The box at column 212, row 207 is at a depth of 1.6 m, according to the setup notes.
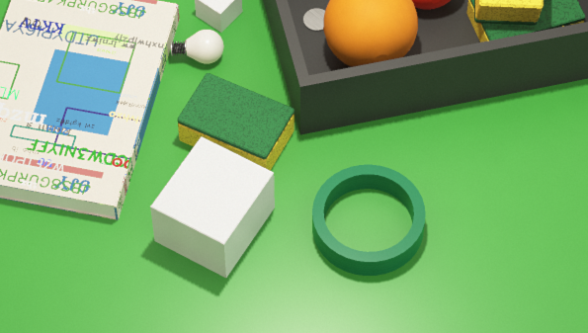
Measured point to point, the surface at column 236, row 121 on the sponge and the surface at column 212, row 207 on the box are 0.1 m apart.
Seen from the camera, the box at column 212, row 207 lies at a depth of 1.6 m.
